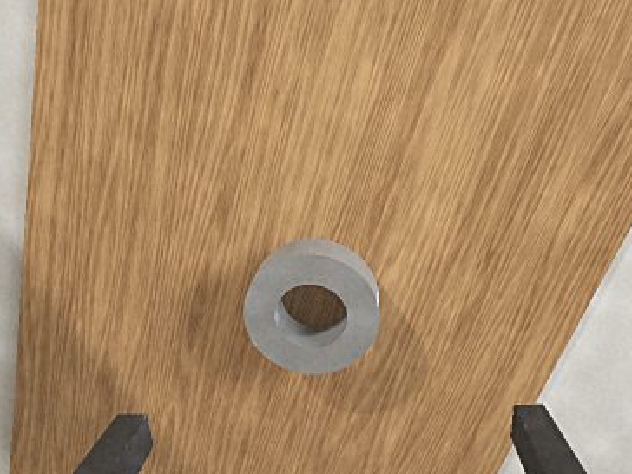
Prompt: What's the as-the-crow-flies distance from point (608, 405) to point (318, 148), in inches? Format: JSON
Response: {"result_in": 7.8}

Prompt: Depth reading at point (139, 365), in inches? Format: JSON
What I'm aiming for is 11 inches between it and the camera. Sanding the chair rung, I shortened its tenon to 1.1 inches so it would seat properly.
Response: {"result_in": 10.4}

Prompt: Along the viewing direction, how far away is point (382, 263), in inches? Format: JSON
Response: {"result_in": 9.1}

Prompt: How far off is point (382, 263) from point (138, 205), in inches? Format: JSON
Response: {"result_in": 4.4}

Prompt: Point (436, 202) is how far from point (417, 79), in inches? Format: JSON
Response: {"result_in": 2.1}

